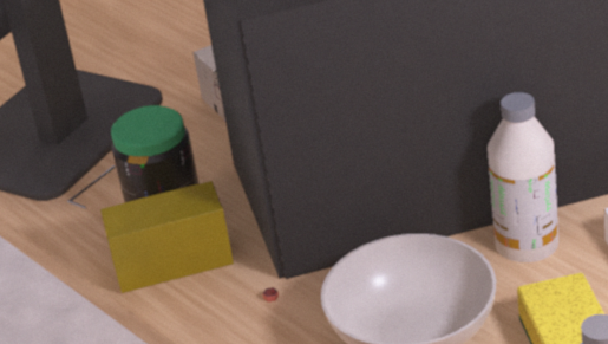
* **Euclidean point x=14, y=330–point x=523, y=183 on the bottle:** 5 ft.
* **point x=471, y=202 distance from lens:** 5 ft.
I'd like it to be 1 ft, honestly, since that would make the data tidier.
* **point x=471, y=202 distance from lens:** 5 ft.
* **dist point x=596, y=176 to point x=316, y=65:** 1 ft.
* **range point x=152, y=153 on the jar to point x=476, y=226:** 1 ft.
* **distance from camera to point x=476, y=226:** 5 ft.
